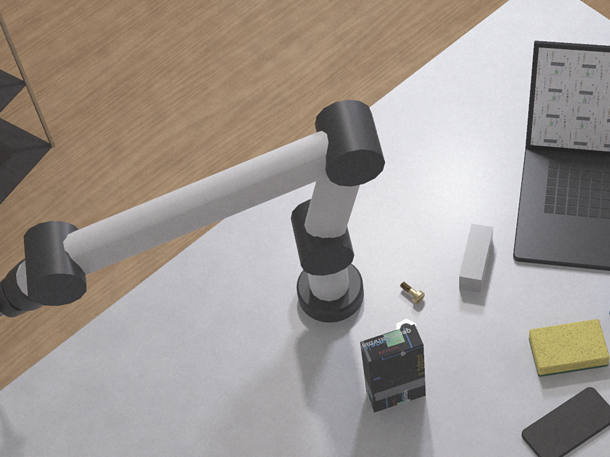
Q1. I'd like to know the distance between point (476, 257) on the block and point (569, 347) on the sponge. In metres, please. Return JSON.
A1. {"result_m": 0.2}

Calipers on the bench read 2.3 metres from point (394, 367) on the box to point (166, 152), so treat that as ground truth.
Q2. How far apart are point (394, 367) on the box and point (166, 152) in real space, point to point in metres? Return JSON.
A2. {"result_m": 2.3}

